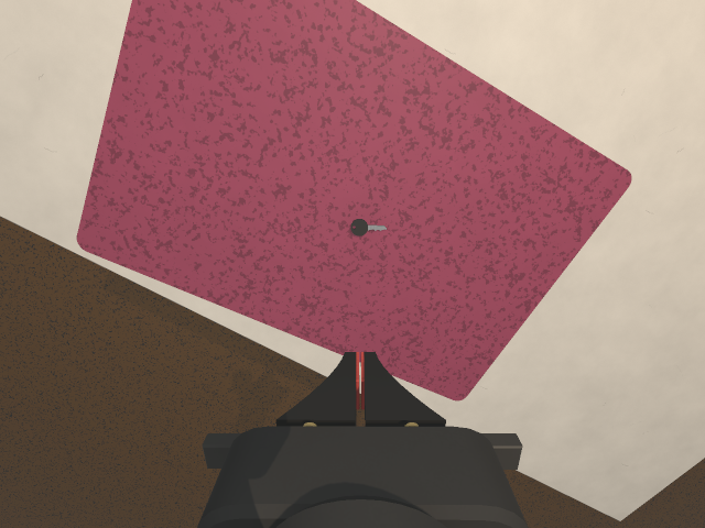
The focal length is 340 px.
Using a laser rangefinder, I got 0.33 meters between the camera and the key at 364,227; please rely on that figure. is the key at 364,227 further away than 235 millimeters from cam yes
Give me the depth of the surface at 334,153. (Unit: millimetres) about 308 millimeters
